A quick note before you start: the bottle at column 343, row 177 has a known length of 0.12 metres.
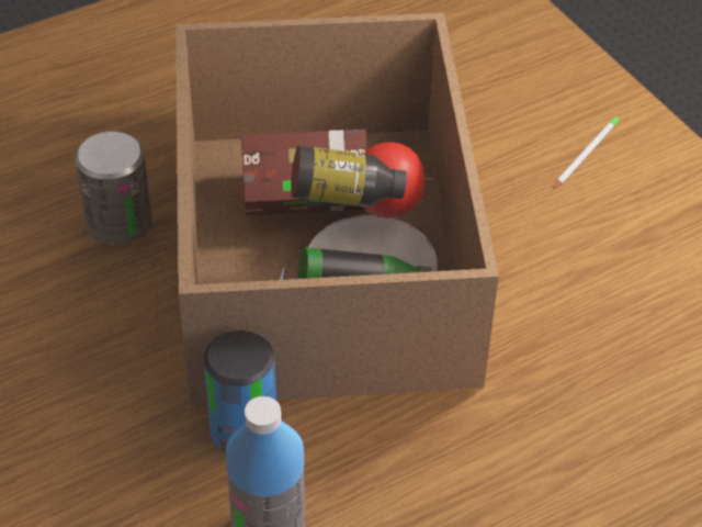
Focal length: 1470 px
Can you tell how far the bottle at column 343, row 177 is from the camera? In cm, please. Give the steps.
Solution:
Real span ~ 12.0 cm (your figure)
Edge pixels: (292, 171), (406, 185)
Span in pixels = sqrt((406 - 292)**2 + (185 - 171)**2) = 115 px
Depth = focal length * real span / span in pixels = 1470 * 12.0 / 115 = 153.4 cm
